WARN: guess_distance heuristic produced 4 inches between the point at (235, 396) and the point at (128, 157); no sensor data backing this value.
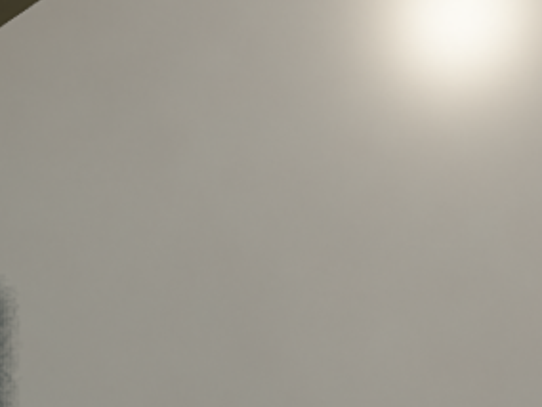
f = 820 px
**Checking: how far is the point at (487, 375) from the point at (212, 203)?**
4 inches.

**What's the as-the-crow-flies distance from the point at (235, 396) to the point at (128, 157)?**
3 inches.

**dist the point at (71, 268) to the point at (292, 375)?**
3 inches.

